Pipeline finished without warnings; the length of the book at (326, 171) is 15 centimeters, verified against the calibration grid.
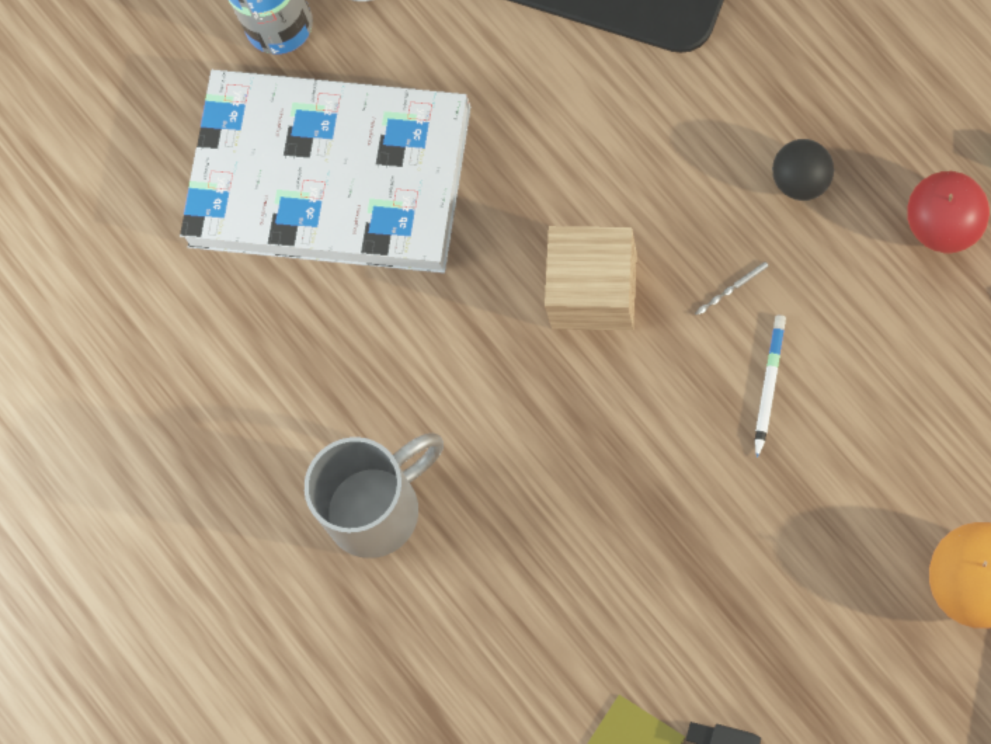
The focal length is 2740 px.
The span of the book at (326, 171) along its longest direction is 15 centimeters.
